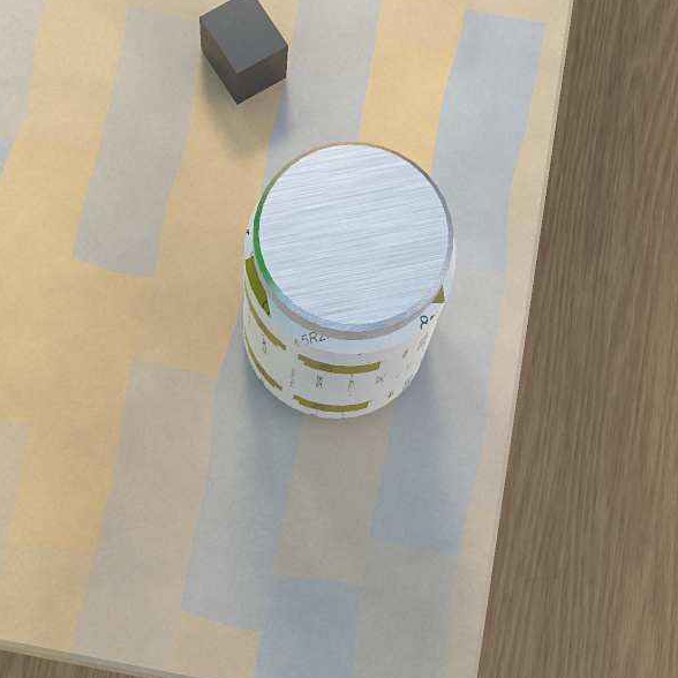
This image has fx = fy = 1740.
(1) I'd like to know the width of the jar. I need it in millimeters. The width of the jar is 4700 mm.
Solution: 4700 mm can't be right. It looks like about 72 mm.
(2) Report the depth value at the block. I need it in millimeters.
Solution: roughly 707 mm
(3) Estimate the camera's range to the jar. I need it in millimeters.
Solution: roughly 579 mm
